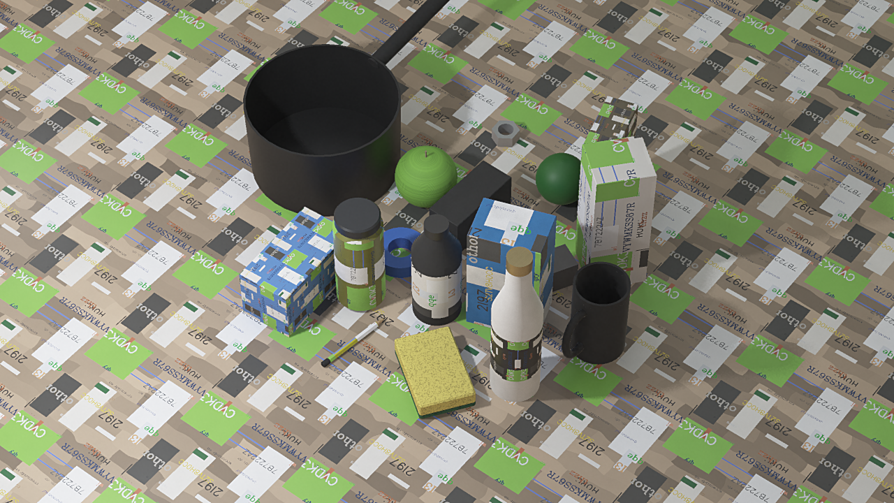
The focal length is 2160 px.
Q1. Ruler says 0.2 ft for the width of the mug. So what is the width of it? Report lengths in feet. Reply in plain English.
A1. In reality, the mug is 0.2 ft wide.

